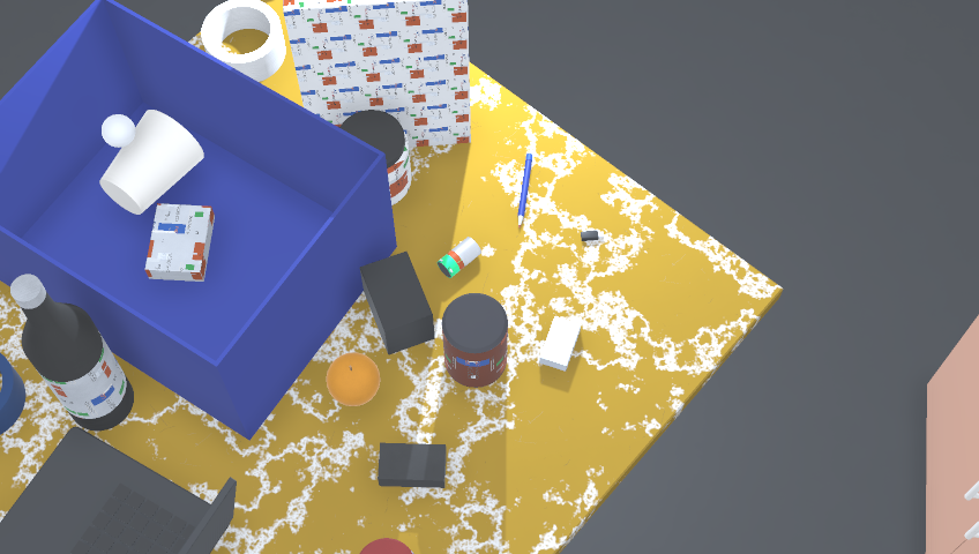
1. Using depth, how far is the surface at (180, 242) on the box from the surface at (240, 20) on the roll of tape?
0.34 m
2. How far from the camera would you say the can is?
1.56 m
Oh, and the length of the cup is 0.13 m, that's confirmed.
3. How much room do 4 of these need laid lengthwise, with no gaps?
0.52 m
